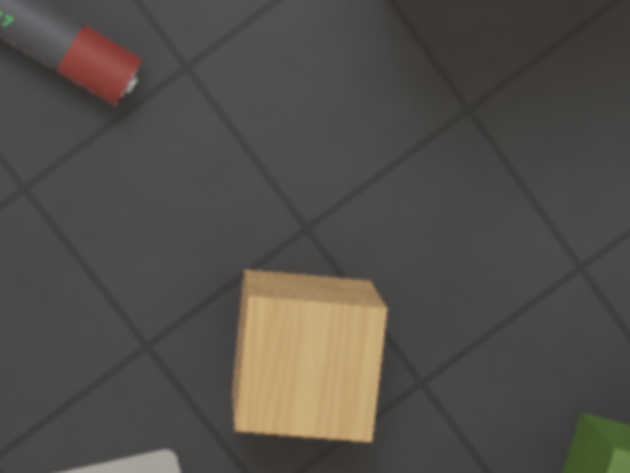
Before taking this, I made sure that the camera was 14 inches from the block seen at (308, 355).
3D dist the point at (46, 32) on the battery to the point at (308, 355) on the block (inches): 4.2
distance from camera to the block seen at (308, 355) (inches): 14
